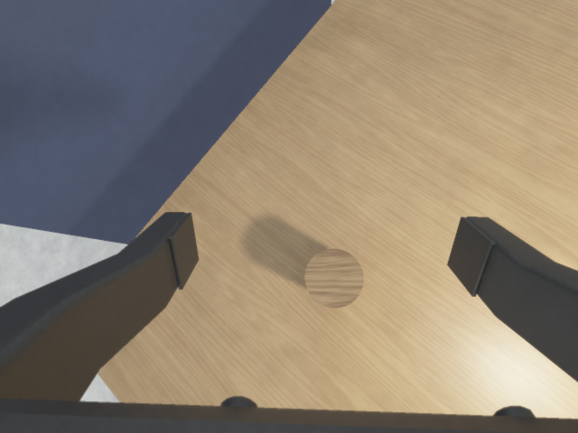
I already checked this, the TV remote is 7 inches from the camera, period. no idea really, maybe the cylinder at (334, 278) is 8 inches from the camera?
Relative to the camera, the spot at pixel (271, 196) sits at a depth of 15 inches.
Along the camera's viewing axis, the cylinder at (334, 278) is 10.4 inches out.
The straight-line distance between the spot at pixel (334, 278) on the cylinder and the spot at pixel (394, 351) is 5 inches.
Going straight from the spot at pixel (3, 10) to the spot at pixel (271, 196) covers 15.9 inches.
